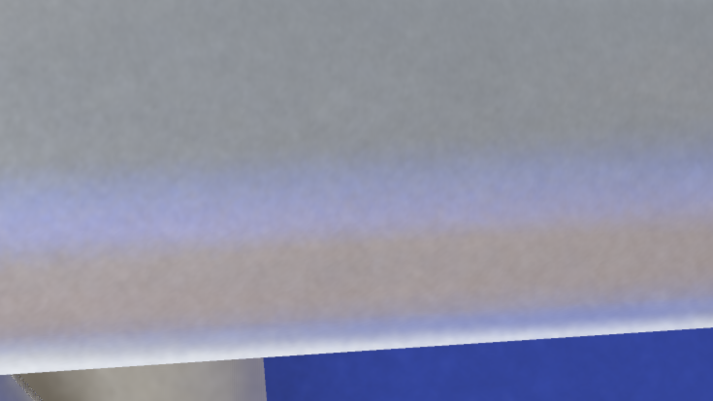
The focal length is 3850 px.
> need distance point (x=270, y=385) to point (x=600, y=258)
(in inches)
9.8 in
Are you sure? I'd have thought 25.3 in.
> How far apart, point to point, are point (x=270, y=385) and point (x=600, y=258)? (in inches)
9.8 in
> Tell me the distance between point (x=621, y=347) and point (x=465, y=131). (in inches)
10.8 in
